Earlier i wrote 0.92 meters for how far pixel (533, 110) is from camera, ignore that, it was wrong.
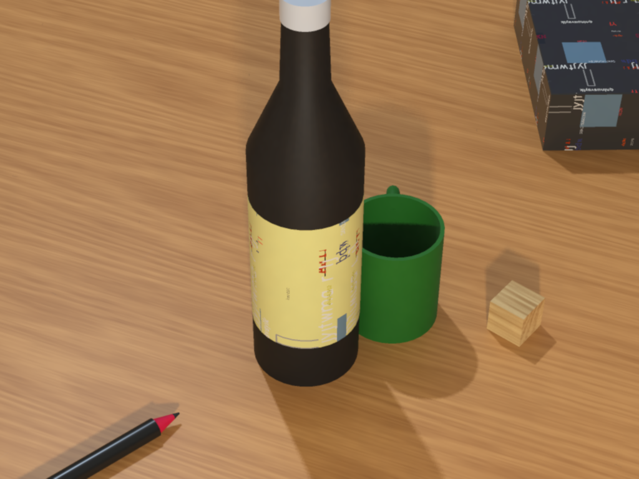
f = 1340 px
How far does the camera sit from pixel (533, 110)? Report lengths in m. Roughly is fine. Around 1.18 meters.
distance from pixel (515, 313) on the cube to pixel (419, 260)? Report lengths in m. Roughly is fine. The distance is about 0.09 meters.
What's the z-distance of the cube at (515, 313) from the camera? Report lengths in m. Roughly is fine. Maybe 0.96 meters.
